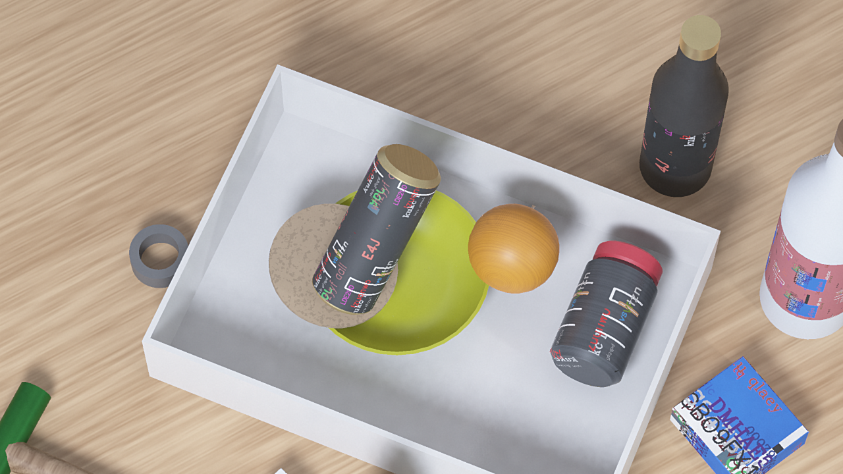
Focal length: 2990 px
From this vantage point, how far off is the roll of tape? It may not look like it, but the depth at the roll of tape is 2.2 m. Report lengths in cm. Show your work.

Distance ≈ 220.0 cm (your figure)
There's nothing to calculate: the depth is 220.0 cm.
